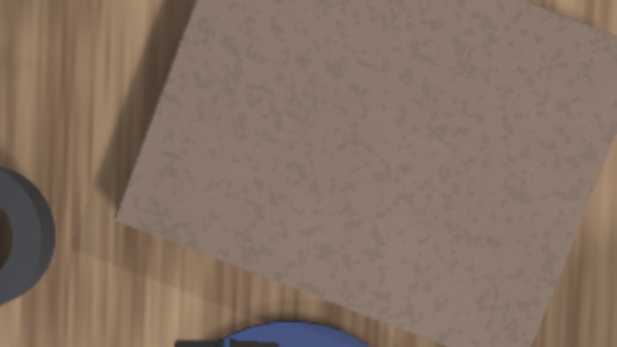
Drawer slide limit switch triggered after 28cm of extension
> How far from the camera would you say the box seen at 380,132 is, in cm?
22.6
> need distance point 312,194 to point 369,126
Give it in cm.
2.9
